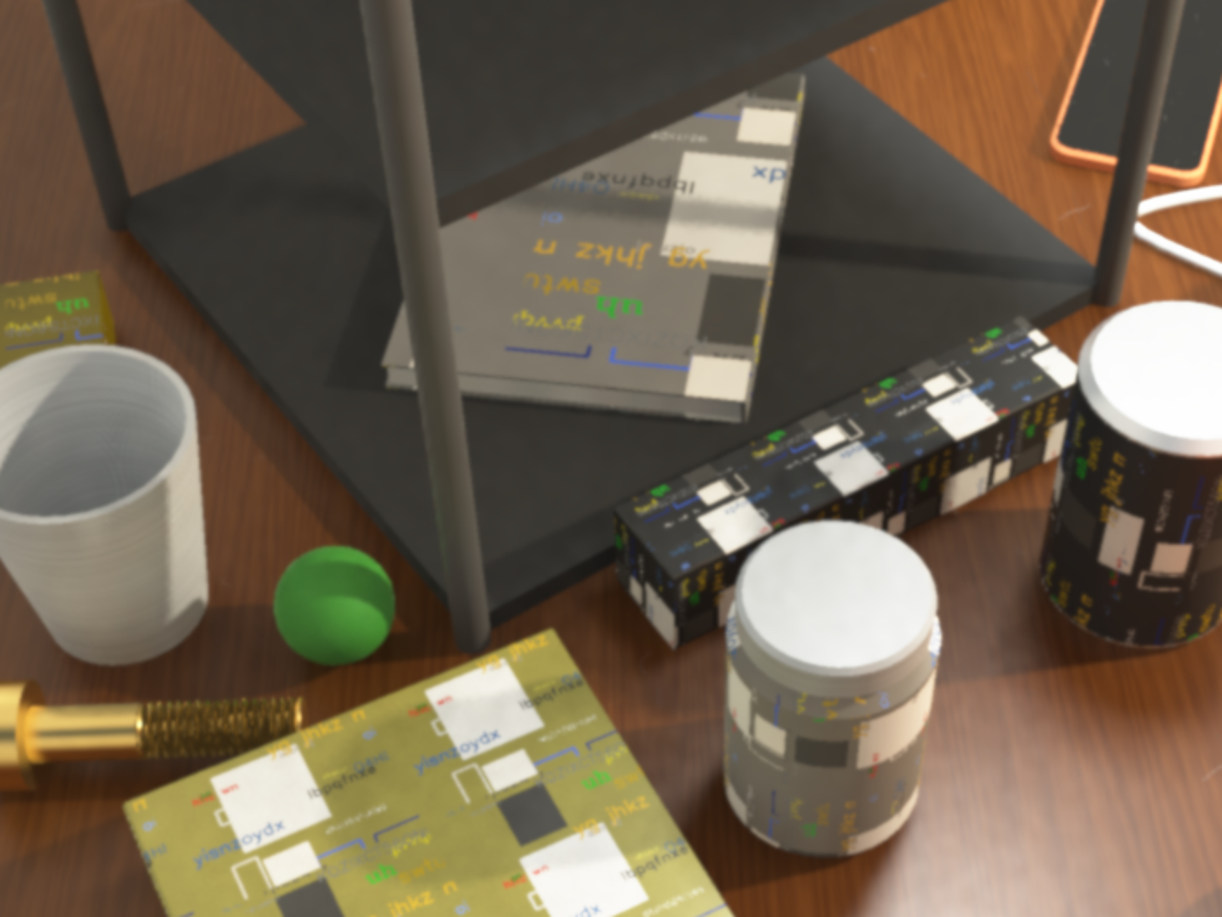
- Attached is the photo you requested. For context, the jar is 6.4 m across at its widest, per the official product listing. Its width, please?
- 6.4 m can't be right. It looks like about 6.4 centimeters.
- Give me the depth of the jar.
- approx. 61.4 centimeters
